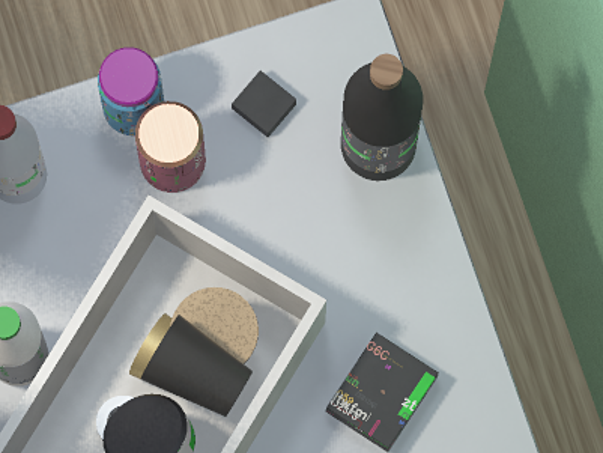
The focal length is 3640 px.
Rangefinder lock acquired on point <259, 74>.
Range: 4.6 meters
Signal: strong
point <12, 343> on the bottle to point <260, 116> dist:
0.5 meters
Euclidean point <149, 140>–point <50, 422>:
0.4 meters
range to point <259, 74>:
4.6 meters
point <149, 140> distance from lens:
4.5 meters
